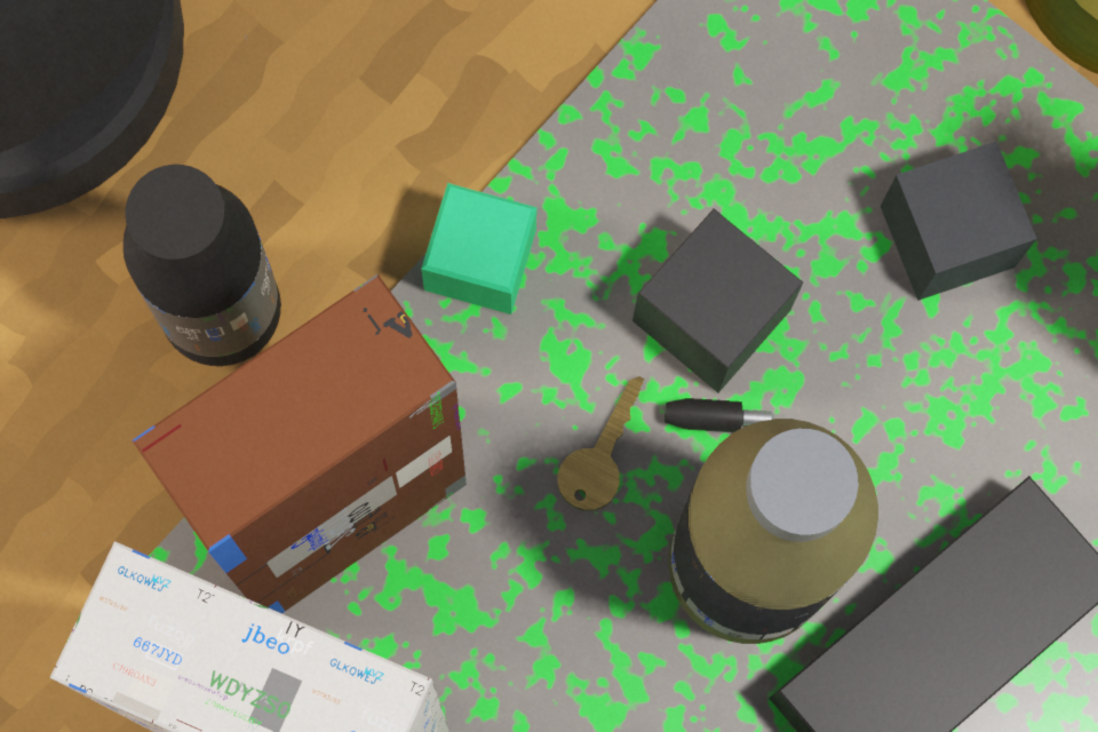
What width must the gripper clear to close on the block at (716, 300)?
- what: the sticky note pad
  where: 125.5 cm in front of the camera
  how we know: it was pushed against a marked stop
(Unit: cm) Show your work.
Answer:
Depth ≈ 80.2 cm
Edges: (668, 259), (763, 341)
Span in pixels = √((763 − 668)² + (341 − 259)²) = 125 px
Focal length ≈ 2390 px
Physical span = depth × span in pixels ÷ focal length = 80.2 × 125 ÷ 2390 = 4.2 cm
